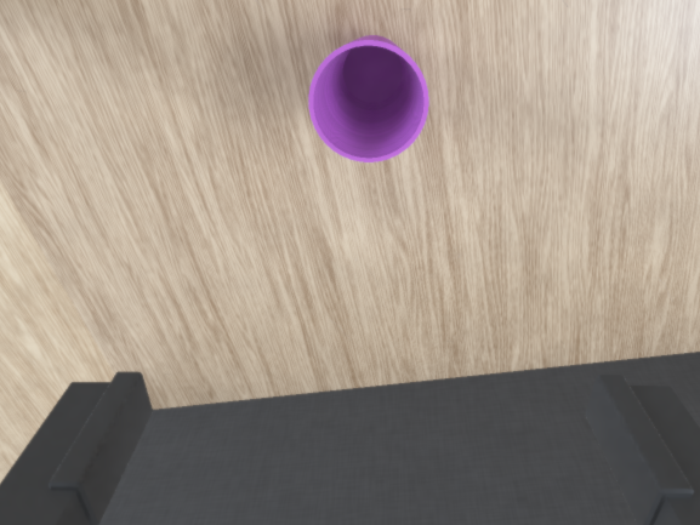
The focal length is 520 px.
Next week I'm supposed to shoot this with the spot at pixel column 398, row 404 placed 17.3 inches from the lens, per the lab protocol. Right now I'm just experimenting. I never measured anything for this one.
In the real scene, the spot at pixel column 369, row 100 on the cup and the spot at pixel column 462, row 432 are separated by 12.9 inches, point to point.
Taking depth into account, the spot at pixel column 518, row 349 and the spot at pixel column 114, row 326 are 17.2 inches apart.
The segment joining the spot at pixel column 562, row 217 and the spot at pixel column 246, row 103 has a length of 11.6 inches.
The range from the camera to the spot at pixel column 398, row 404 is 22 inches.
